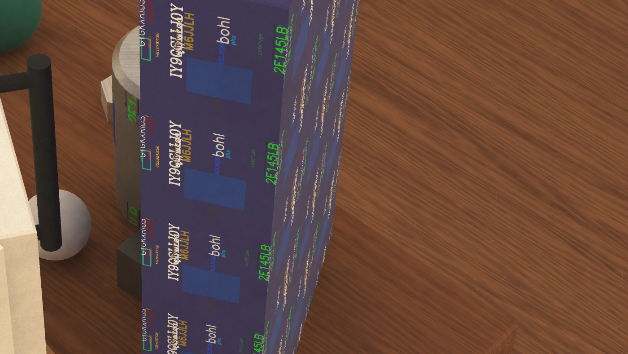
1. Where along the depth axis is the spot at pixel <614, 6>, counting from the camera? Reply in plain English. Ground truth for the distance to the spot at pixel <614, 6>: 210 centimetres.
I'll go with the given 210 centimetres.
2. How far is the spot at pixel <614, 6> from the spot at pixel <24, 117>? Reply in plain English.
I get 138.7 centimetres.
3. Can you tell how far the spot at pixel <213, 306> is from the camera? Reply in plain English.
The depth is 60 centimetres.
